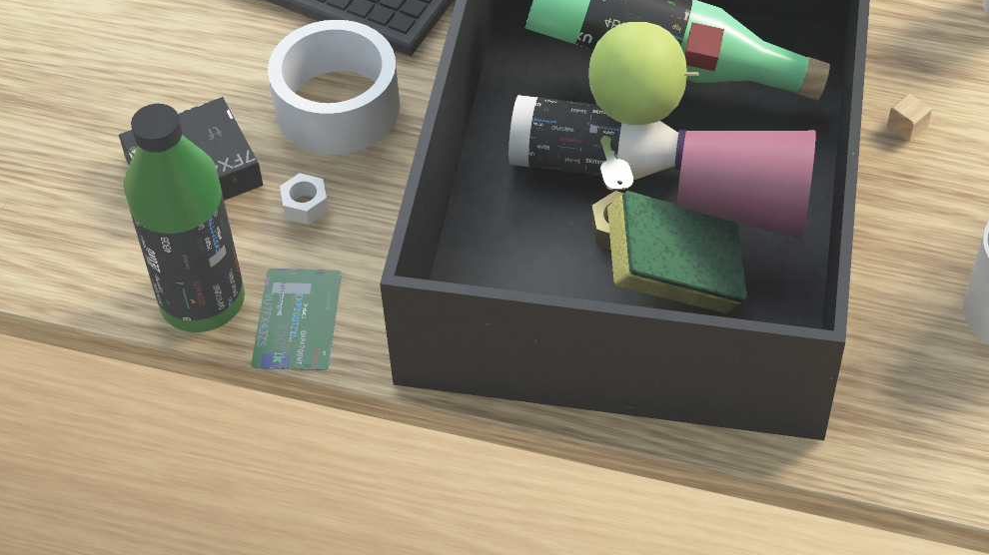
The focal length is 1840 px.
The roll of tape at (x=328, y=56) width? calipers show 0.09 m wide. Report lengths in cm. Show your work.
Actual size ≈ 9.0 cm (your figure)
No estimate is needed, so the answer is 9.0 cm.
